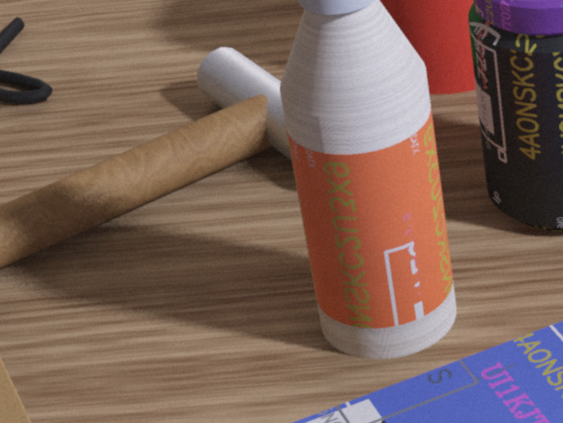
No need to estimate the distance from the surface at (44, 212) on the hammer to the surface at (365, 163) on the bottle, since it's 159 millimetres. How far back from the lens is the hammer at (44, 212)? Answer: approx. 663 millimetres
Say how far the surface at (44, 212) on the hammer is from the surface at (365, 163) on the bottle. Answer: 159 millimetres
